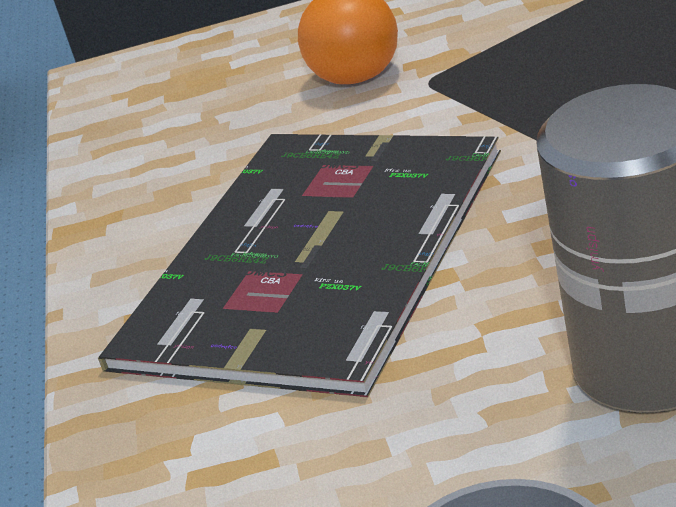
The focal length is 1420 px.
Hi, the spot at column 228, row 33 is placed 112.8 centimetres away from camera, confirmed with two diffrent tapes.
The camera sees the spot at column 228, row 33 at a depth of 112.8 centimetres.
